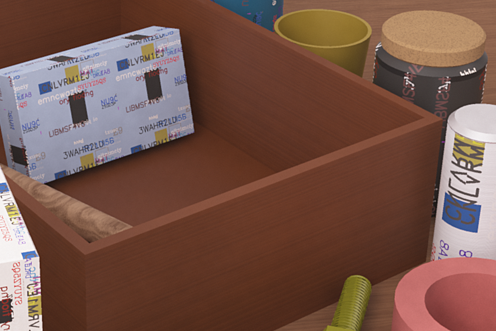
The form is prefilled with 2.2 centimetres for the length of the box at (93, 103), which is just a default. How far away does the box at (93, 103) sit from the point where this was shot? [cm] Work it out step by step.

Real size ≈ 16.7 cm
Endpoints: (2, 131), (186, 79)
Size in the image = √((186 − 2)² + (131 − 79)²) = 191 px
Focal length ≈ 1300 px
Distance = focal length × real size ÷ size in the image = 1300 × 16.7 ÷ 191 = 113.7 cm
